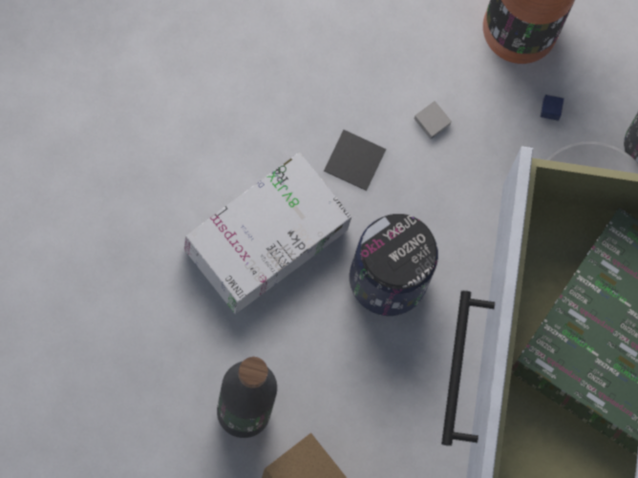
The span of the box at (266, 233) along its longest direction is 0.17 m.
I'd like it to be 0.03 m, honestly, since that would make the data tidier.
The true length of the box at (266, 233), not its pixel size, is 0.17 m.
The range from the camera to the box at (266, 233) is 3.77 m.
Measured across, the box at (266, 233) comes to 0.1 m.
